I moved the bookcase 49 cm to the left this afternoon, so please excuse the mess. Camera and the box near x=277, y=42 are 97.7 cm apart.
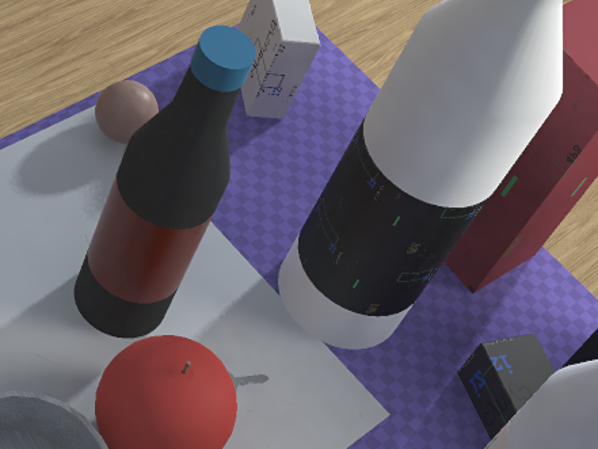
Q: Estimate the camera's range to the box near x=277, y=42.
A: 97.7 cm
